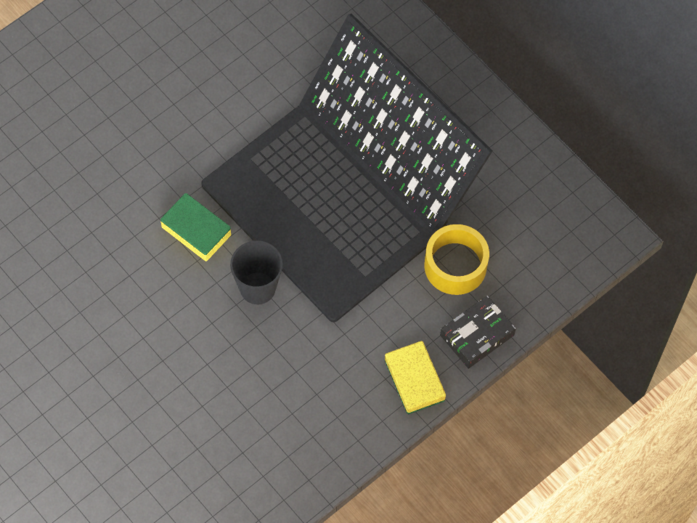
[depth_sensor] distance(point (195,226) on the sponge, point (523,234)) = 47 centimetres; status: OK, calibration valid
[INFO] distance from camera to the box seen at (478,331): 285 centimetres
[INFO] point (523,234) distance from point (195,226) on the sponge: 47 centimetres
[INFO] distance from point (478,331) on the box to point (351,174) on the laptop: 31 centimetres
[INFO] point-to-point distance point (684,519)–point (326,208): 101 centimetres
